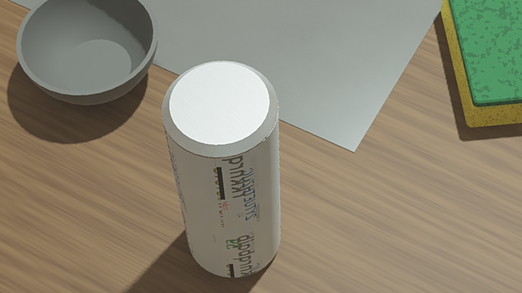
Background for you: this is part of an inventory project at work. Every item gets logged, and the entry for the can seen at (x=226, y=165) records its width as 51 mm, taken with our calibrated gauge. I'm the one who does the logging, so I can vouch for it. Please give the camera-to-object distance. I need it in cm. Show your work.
True span = 5.1 cm (as stated)
Edge pixels: (173, 170), (278, 168)
Span in the image = sqrt((278 - 173)**2 + (170 - 168)**2) = 105 px
Focal length ~ 940 px
Depth = focal length * true span / span in the image = 940 * 5.1 / 105 = 45.7 cm
